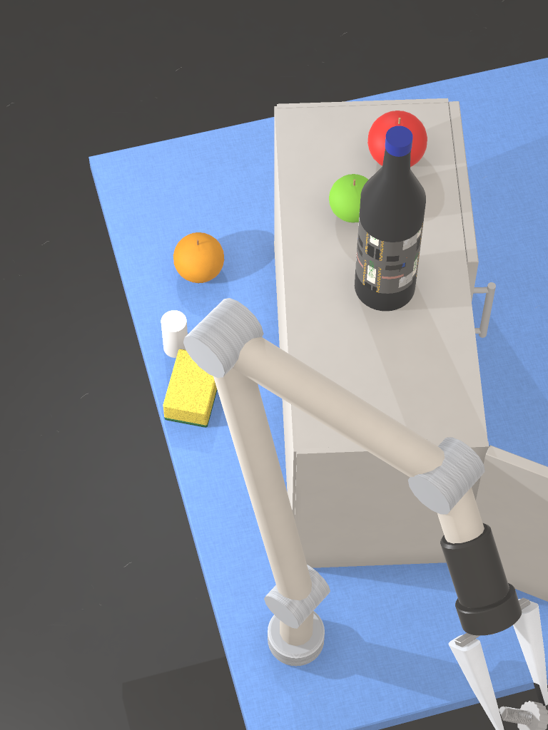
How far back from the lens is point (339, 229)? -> 2.33 metres
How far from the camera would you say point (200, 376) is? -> 2.55 metres
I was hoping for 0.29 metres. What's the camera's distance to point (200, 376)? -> 2.55 metres
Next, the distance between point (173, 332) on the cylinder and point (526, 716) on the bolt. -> 0.8 metres
